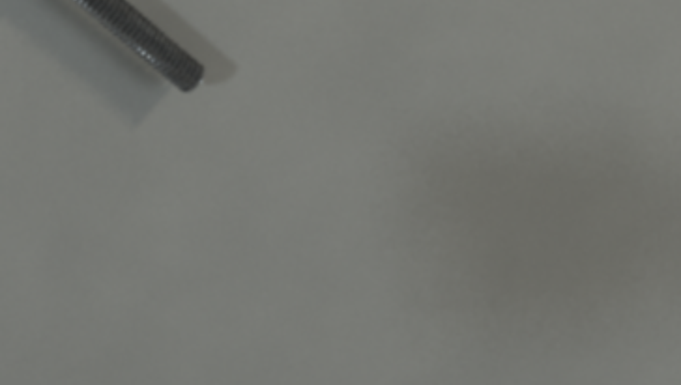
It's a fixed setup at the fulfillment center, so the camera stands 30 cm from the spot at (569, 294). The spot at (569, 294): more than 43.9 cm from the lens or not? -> no
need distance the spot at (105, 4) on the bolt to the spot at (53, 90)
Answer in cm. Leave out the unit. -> 2.2
